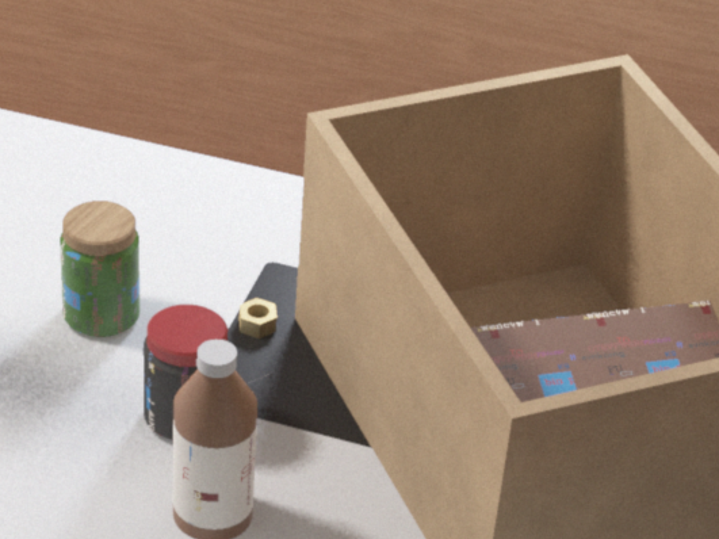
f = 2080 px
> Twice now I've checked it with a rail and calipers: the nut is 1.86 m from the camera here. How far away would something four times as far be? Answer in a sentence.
Going by the figure you gave, it's 7.44 m.
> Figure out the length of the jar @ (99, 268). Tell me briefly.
0.12 m end to end.
